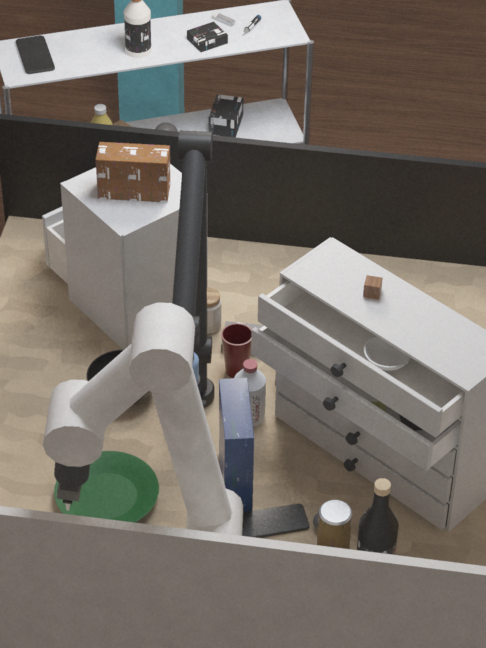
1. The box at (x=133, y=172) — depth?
3.74 m
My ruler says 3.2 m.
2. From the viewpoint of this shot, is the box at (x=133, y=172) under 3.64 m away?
Yes
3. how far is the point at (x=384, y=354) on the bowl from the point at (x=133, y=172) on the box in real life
0.6 m
